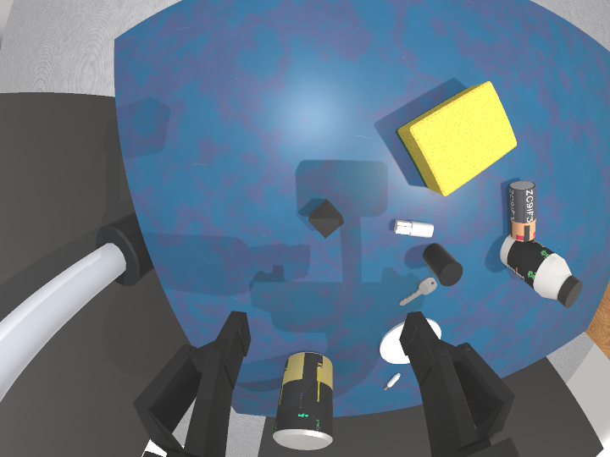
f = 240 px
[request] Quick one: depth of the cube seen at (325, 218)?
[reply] 0.205 m.
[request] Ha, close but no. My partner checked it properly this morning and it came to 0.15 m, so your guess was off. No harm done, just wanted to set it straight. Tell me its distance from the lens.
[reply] 0.15 m.
